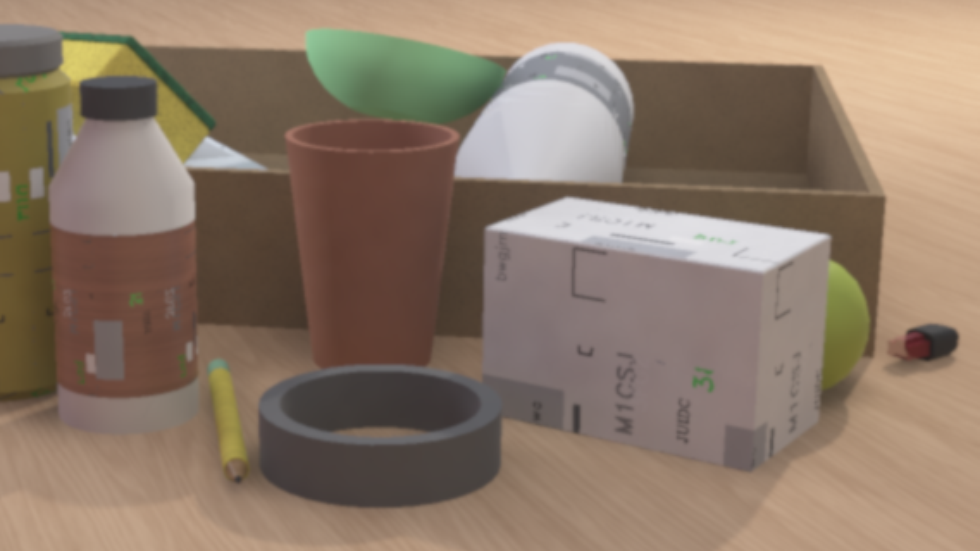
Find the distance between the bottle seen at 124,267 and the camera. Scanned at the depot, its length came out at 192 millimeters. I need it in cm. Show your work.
Actual span ≈ 19.2 cm (as stated)
Endpoints: (118, 76), (128, 432)
Span in pixels = √((128 − 118)² + (432 − 76)²) = 356 px
Focal length ≈ 1810 px
Distance = focal length × actual span ÷ span in pixels = 1810 × 19.2 ÷ 356 = 97.6 cm
